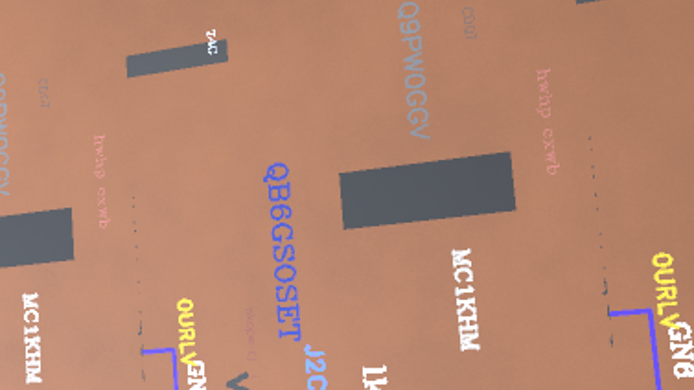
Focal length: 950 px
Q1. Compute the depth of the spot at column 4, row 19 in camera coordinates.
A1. about 35.3 centimeters

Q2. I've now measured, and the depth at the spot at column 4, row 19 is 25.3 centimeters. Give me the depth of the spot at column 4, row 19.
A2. 25.3 centimeters

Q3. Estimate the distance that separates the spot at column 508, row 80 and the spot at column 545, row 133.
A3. about 1.5 centimeters

